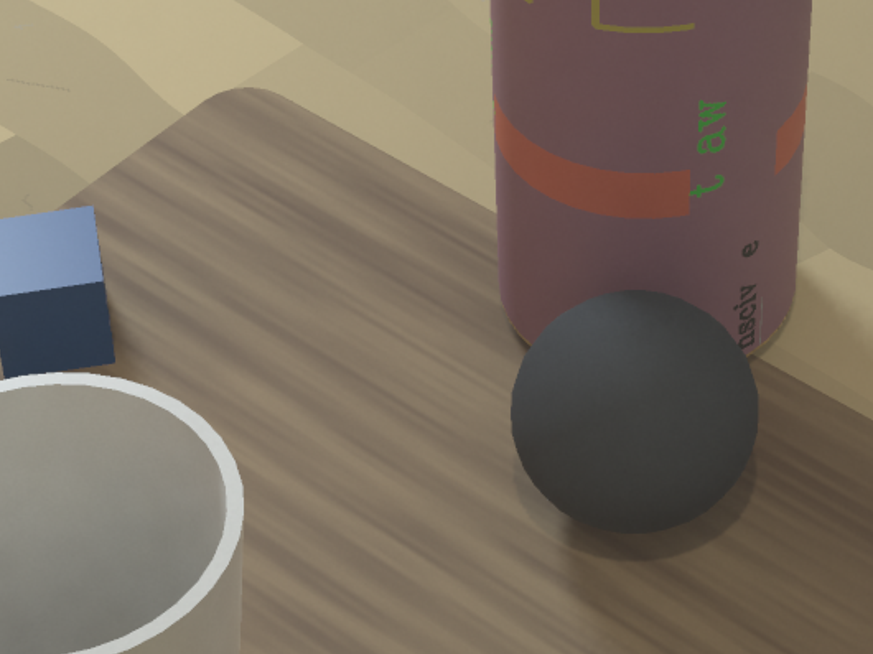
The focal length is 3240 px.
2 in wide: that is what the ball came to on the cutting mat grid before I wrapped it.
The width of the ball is 2 in.
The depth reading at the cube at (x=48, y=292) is 29.3 in.
